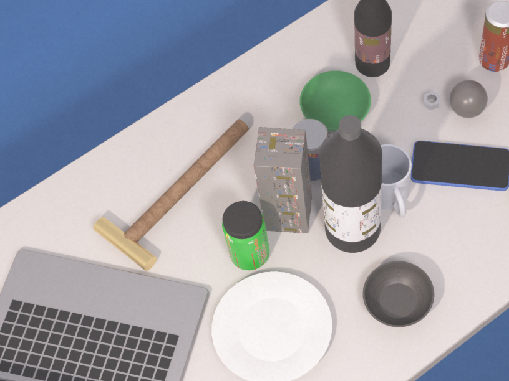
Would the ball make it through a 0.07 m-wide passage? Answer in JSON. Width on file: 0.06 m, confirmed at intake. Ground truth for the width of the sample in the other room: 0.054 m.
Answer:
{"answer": true}
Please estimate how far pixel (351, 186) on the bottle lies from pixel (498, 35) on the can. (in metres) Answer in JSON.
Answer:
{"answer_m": 0.42}
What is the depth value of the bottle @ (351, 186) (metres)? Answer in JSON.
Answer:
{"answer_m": 1.55}
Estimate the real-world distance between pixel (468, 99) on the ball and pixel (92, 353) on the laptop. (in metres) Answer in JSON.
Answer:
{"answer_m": 0.7}
